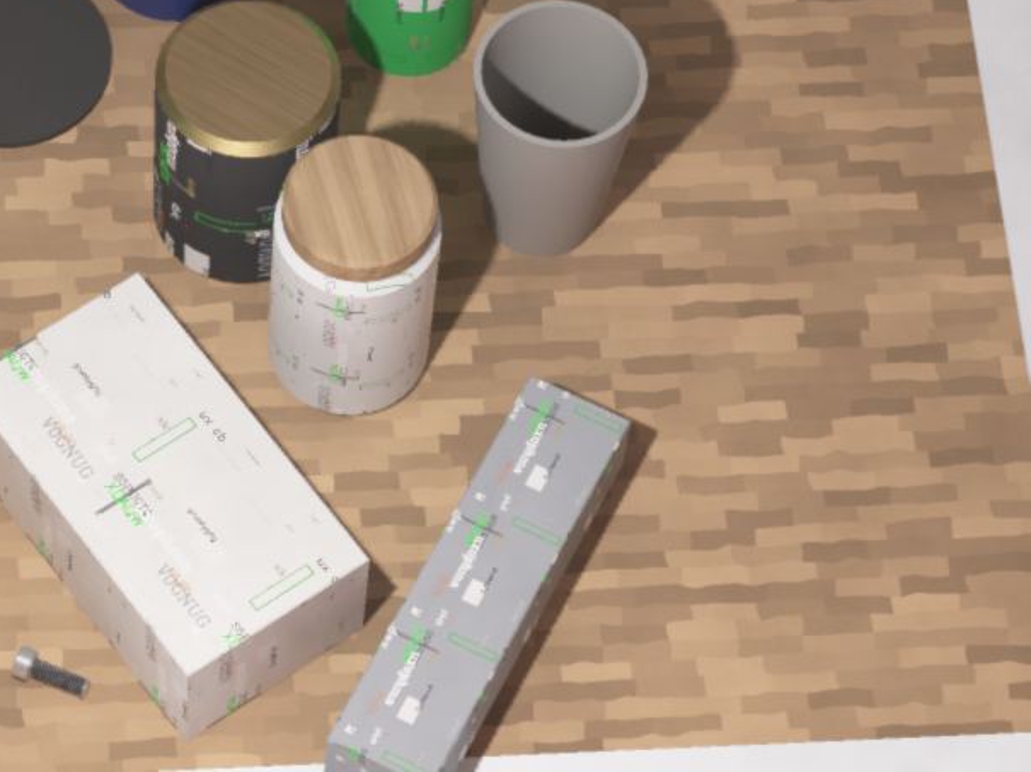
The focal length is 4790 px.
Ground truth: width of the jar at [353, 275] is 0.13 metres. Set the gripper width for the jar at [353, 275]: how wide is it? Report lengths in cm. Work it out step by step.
Physical size ≈ 13.0 cm, as given
There's nothing to calculate: the width is 13.0 cm.
